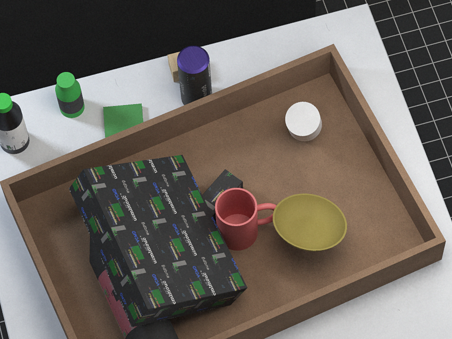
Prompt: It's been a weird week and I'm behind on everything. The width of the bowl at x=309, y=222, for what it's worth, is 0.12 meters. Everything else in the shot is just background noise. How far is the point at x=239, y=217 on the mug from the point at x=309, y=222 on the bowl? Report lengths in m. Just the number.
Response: 0.12

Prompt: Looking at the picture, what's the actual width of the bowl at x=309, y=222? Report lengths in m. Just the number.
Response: 0.12

